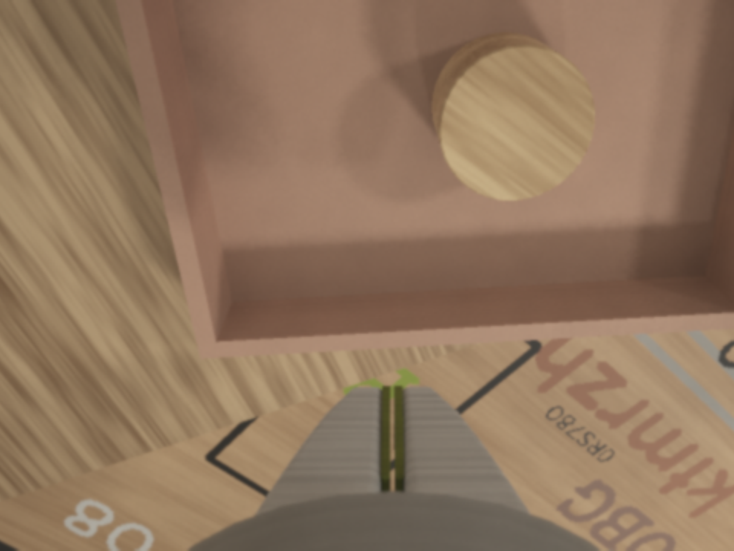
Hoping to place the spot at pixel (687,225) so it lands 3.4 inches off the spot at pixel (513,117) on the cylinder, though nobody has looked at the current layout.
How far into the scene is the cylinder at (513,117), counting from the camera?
5.6 inches

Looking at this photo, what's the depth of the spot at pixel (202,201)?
6.7 inches

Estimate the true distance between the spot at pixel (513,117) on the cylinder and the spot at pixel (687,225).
2.9 inches

